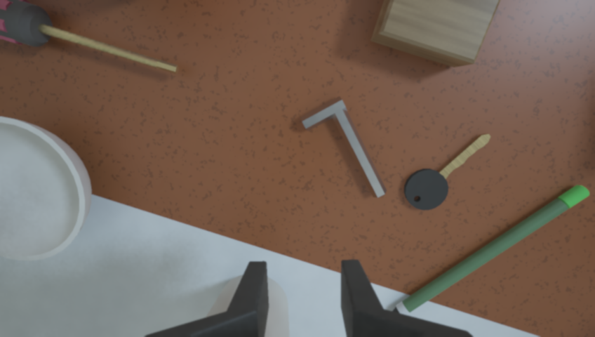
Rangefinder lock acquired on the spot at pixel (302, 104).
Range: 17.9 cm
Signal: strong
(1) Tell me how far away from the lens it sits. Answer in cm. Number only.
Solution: 17.9
